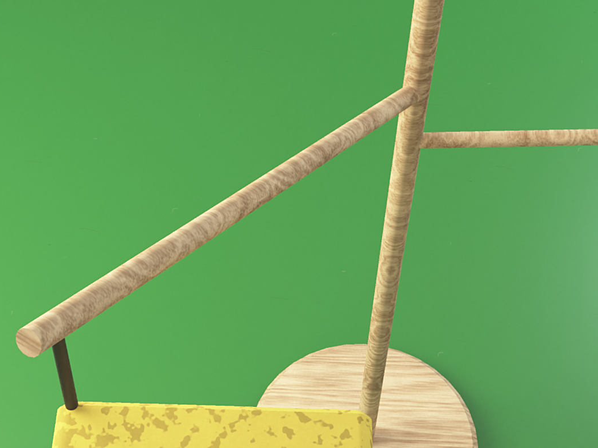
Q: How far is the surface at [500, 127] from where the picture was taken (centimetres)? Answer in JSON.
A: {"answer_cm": 78.4}
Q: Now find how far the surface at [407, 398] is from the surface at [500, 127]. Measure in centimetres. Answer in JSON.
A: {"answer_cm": 20.8}
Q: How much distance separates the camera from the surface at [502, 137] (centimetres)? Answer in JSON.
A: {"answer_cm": 45.8}
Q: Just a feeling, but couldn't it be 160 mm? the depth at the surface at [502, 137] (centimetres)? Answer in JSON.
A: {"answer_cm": 45.8}
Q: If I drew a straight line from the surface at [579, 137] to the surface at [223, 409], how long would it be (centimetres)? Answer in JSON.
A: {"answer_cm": 20.5}
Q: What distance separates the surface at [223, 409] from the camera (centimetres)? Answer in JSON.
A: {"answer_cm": 30.4}
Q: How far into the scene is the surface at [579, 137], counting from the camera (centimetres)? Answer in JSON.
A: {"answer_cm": 45.6}
